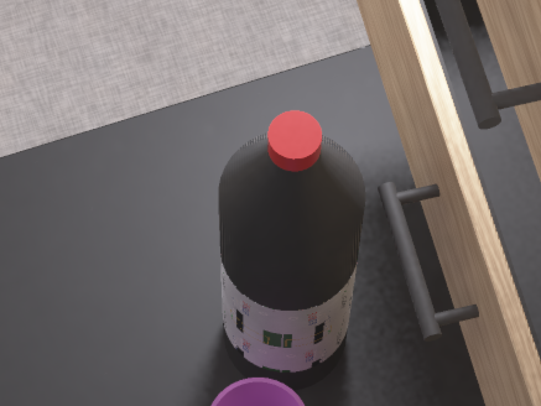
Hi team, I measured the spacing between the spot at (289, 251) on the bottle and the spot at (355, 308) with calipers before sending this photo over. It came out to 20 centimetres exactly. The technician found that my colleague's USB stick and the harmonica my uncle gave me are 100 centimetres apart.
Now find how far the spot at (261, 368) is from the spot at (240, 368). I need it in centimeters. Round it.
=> Approx. 3 centimetres.
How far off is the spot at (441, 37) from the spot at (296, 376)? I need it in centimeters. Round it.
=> Approx. 20 centimetres.
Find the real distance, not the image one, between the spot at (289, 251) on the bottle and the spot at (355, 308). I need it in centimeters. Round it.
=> 20 centimetres.
